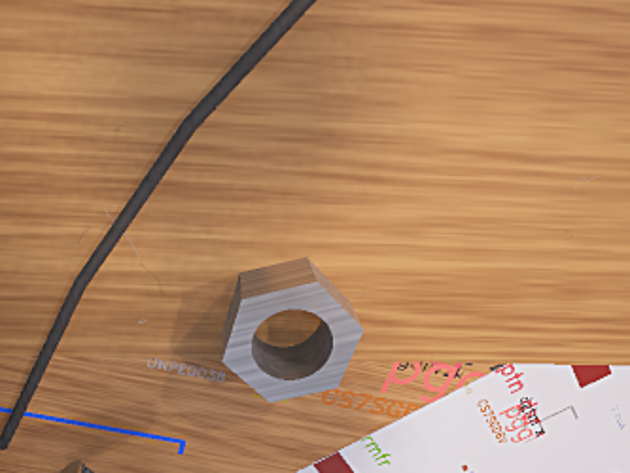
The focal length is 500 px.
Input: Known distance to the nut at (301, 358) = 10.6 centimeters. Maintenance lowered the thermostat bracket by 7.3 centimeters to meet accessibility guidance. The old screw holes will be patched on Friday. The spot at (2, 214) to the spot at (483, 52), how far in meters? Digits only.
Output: 0.094
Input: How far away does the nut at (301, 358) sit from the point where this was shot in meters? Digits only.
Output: 0.106
